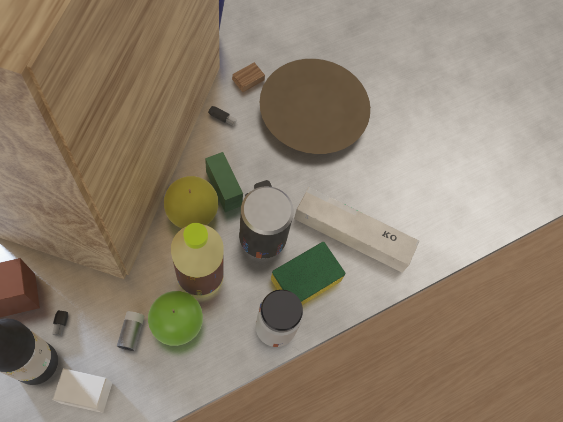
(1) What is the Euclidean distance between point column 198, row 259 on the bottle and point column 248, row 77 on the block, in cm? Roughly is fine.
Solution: It's about 40 cm.
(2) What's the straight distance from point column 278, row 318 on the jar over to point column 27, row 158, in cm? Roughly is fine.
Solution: That's roughly 37 cm.
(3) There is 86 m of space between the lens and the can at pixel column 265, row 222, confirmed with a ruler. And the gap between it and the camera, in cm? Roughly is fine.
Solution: I think there's been a mix-up: it looks like 86 cm, not 86 m.
